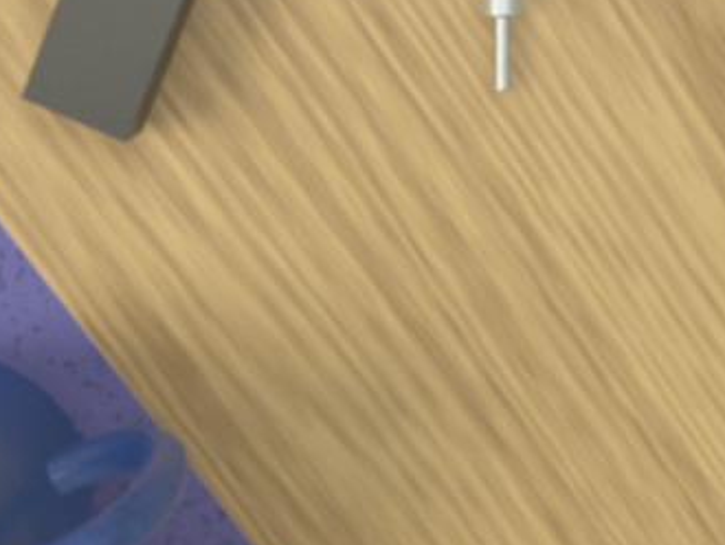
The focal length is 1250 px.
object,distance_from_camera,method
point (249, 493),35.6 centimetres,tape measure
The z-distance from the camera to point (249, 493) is 35.6 centimetres.
